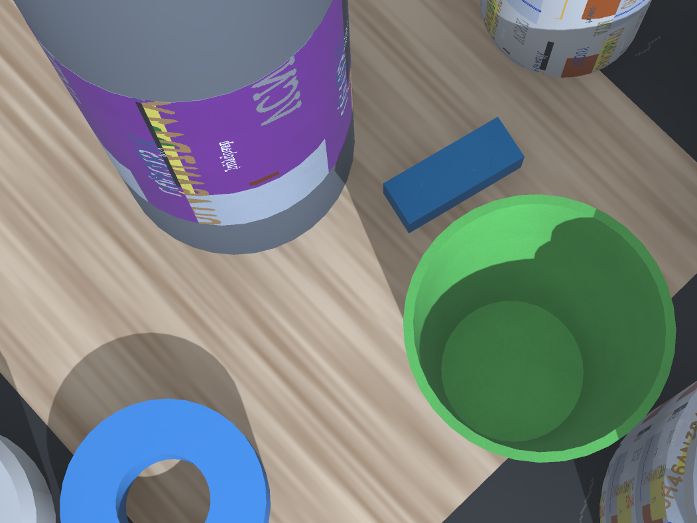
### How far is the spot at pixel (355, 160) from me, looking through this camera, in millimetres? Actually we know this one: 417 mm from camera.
417 mm

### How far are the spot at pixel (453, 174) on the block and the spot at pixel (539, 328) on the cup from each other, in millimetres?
54 mm

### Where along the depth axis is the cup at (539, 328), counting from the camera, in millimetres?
399 mm

